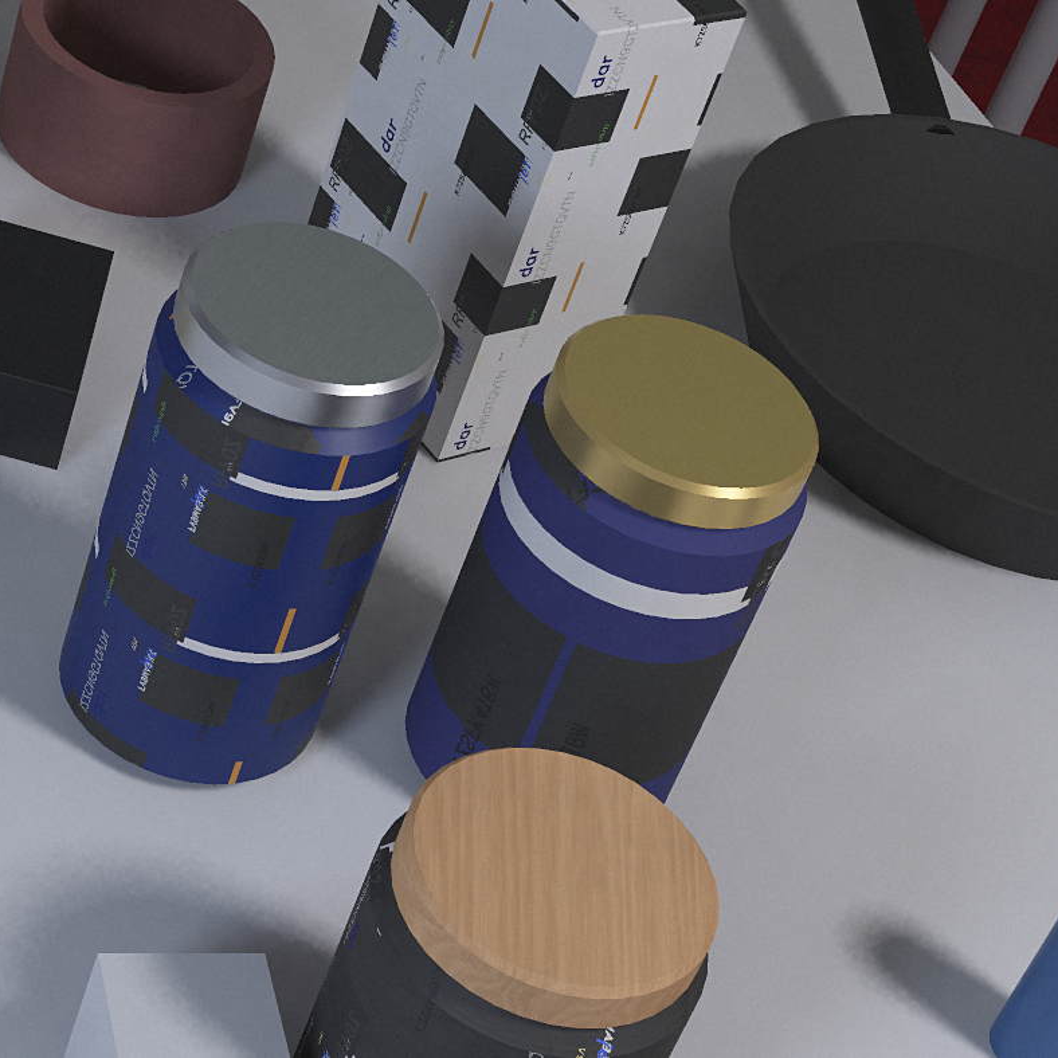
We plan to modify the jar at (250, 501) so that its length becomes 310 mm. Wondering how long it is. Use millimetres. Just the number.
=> 164
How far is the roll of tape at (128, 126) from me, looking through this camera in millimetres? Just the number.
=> 1078
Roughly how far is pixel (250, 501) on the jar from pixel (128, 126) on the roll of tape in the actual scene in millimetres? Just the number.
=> 286
